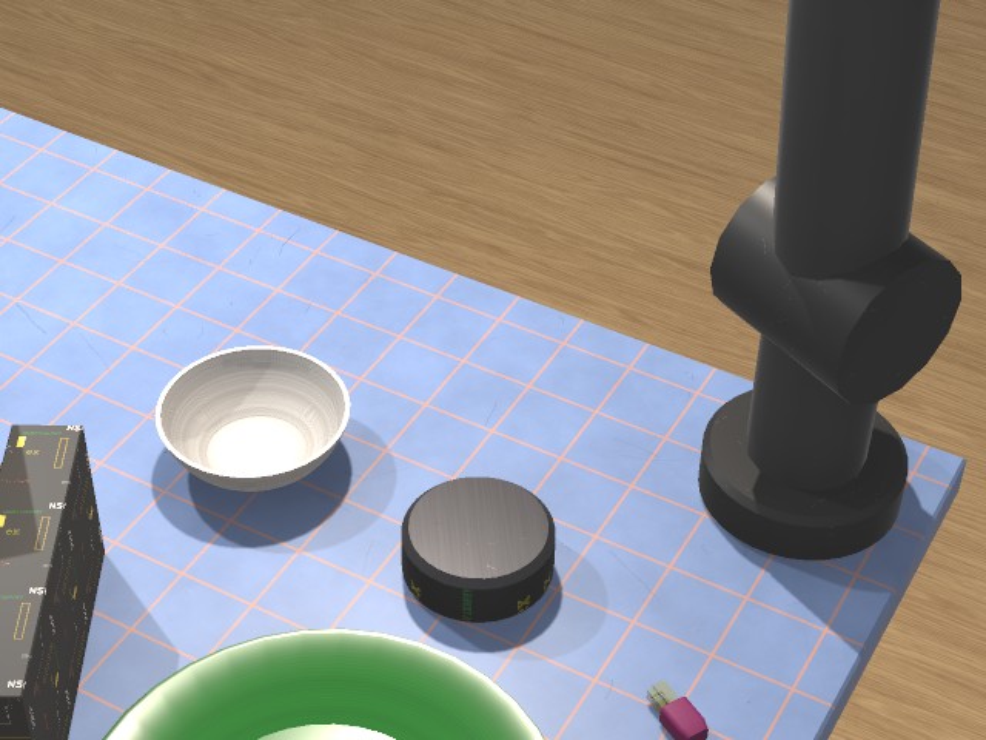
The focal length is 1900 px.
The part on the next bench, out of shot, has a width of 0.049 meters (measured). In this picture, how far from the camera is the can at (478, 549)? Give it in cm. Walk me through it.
Real size ≈ 8.2 cm
Edges: (402, 549), (553, 549)
Size in pixels = 553 - 402 = 151 px
Distance from the camera = focal length × real size / size in pixels = 1900 × 8.2 / 151 = 103.2 cm
